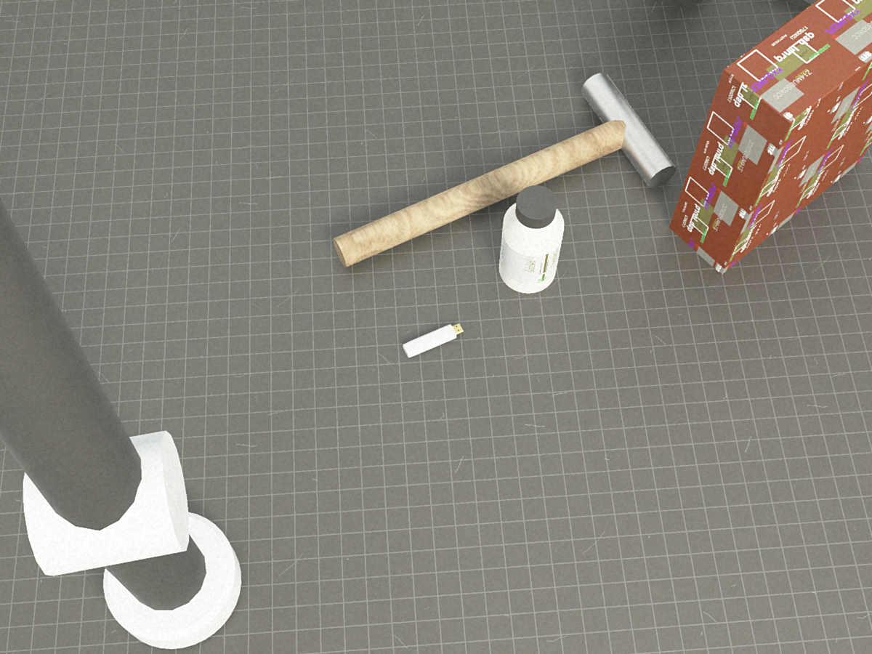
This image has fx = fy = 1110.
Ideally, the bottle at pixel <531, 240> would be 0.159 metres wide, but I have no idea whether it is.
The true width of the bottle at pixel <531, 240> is 0.044 metres.
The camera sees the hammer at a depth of 0.908 metres.
